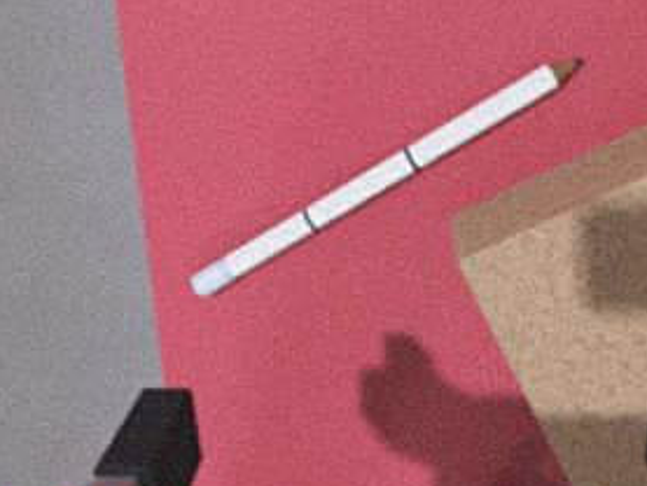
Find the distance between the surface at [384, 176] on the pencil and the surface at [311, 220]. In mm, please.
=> 26
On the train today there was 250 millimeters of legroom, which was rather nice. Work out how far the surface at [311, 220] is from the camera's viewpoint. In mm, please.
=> 224
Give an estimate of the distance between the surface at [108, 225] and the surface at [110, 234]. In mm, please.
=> 13
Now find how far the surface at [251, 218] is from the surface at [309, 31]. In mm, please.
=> 60
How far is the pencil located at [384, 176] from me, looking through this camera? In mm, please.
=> 216
